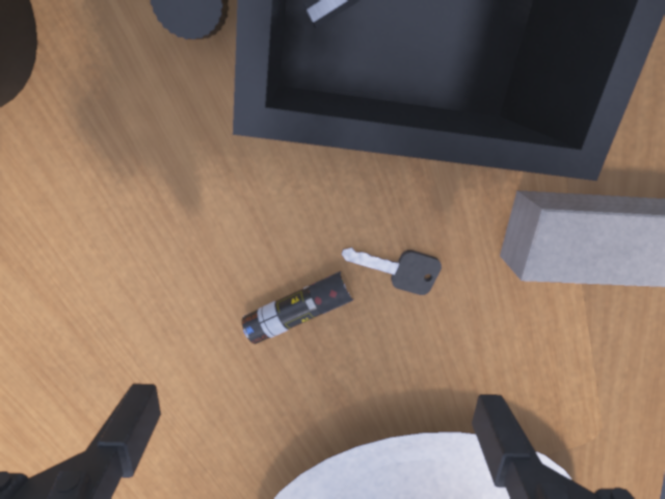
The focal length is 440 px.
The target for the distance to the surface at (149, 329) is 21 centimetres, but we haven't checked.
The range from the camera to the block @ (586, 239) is 16.9 centimetres.
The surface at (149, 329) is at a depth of 20.6 centimetres.
